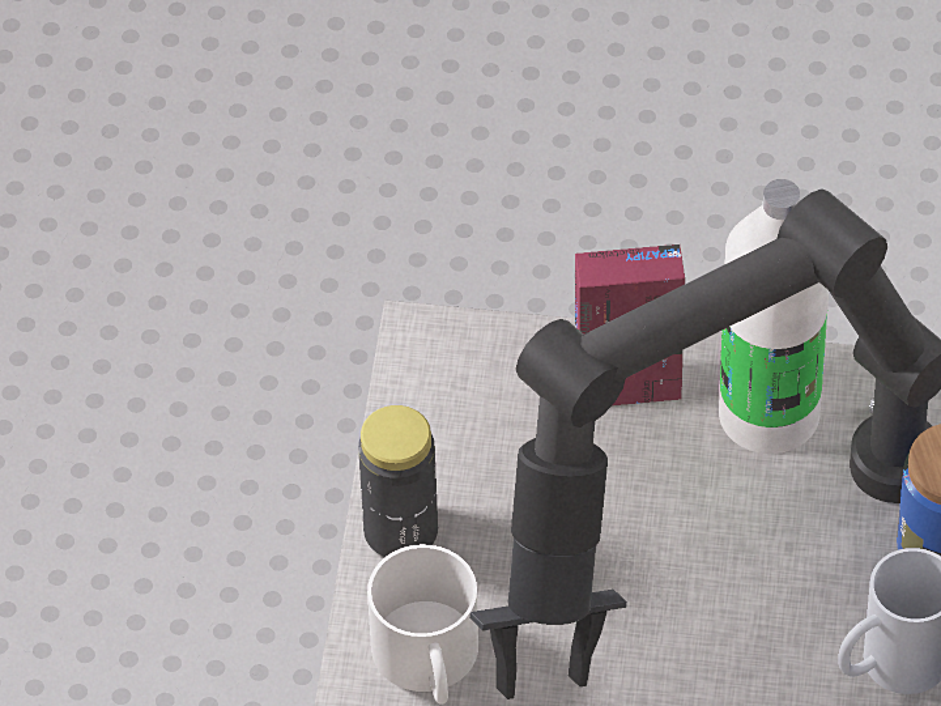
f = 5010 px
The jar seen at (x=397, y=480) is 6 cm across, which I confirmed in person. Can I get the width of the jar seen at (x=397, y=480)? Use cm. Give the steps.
Actual size: about 6.0 cm (from the question)
No estimate is needed, so the answer is 6.0 cm.
